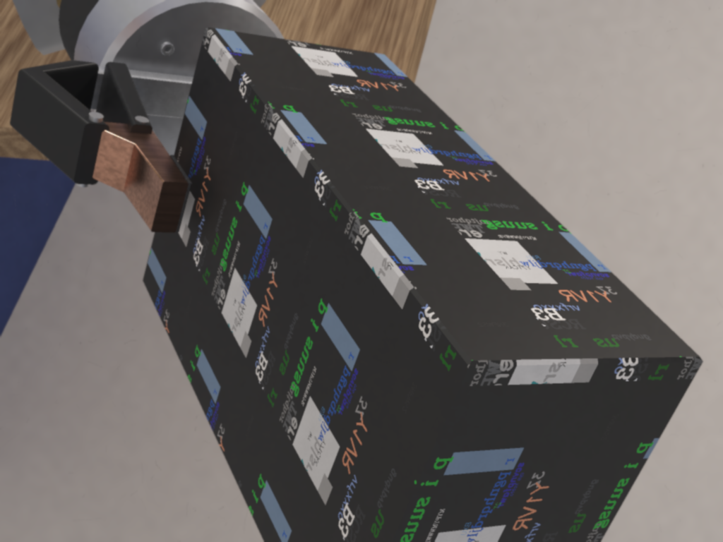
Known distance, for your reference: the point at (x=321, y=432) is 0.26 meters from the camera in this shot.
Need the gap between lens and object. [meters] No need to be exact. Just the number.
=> 0.26
